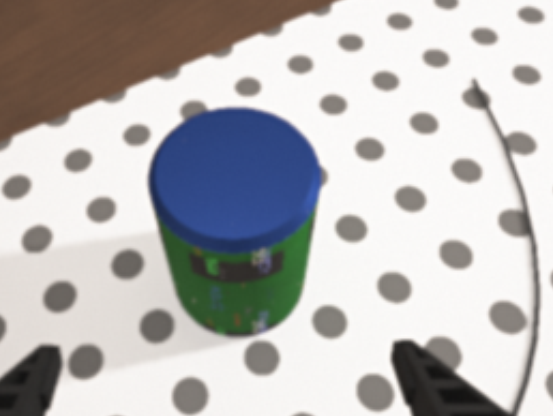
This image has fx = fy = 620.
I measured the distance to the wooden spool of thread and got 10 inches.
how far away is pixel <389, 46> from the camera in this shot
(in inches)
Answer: The camera is separated from pixel <389, 46> by 17.6 inches.
